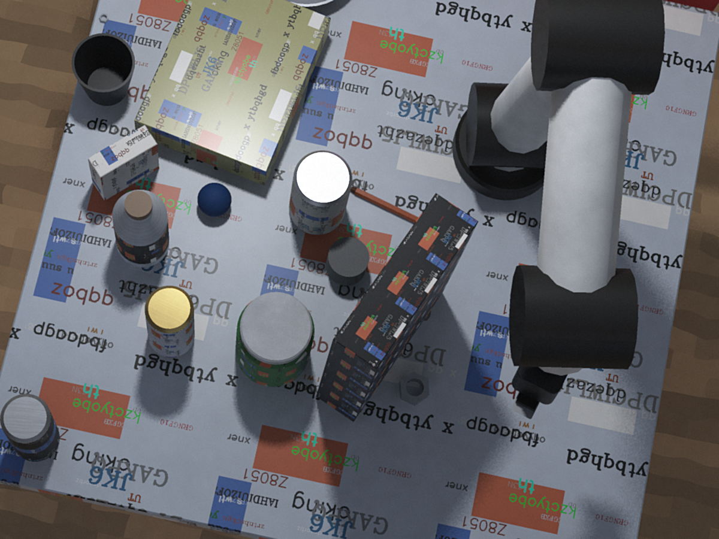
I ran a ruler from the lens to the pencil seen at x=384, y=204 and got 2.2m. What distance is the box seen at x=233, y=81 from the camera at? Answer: Around 2.18m.
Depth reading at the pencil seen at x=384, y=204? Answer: 2.2m.
